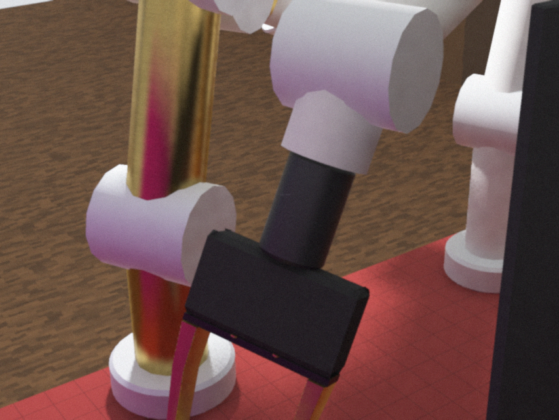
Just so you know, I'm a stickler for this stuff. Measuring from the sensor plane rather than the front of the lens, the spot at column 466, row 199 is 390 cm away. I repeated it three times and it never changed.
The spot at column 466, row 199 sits 390 cm from the camera.
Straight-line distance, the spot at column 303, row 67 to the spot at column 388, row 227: 291 cm.
